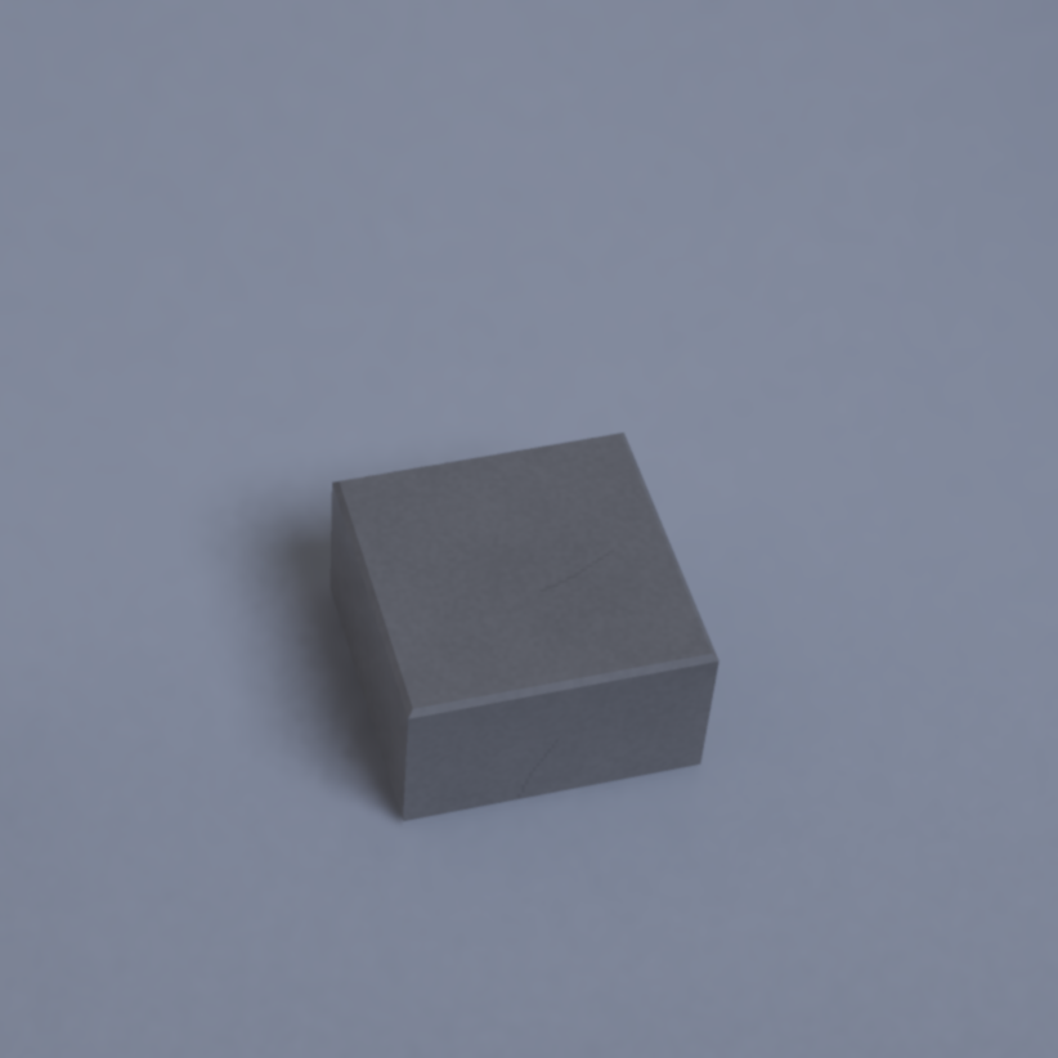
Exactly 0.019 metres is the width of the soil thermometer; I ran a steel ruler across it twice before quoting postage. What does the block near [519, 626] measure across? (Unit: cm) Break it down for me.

Depth ≈ 31.5 cm
Endpoints: (351, 654), (688, 590)
Size in pixels = √((688 - 351)² + (654 - 590)²) = 343 px
Focal length ≈ 2920 px
Real size = depth × size in pixels / focal length = 31.5 × 343 / 2920 = 3.7 cm
